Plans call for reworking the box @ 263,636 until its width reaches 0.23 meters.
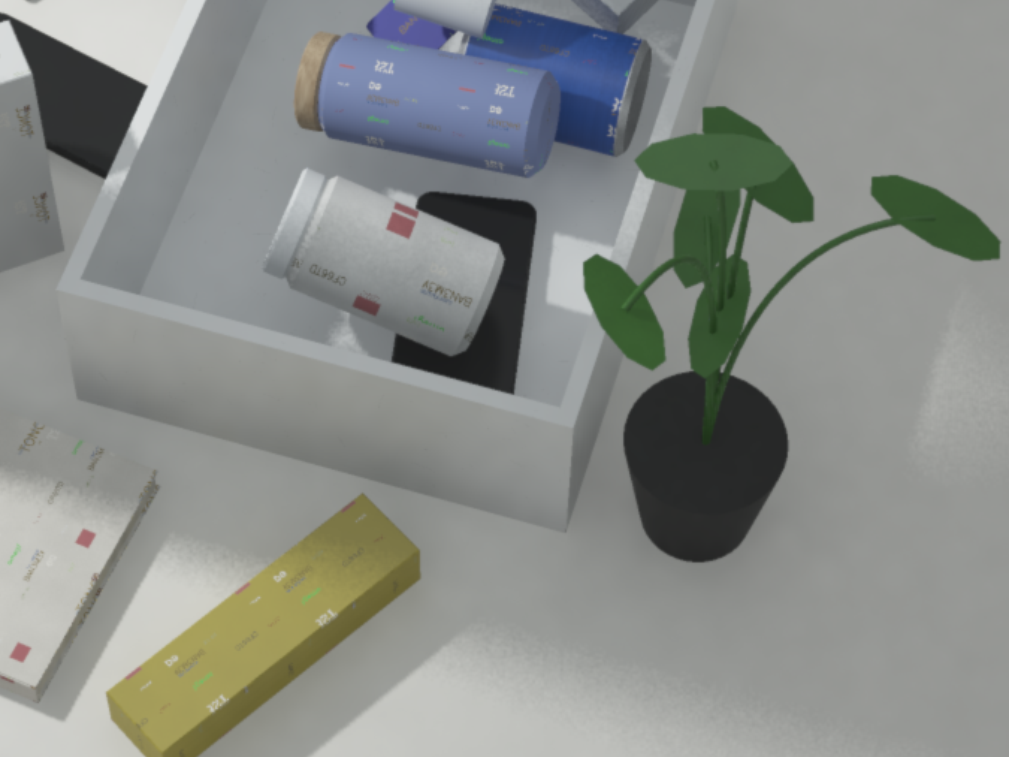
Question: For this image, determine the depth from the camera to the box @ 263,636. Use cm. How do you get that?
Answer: Real size ≈ 5.7 cm
Opposite edges: (233, 594), (297, 675)
Size in the image = √((297 - 233)² + (675 - 594)²) = 103 px
Focal length ≈ 3060 px
Depth = focal length · real size / size in the image = 3060 · 5.7 / 103 = 169.3 cm
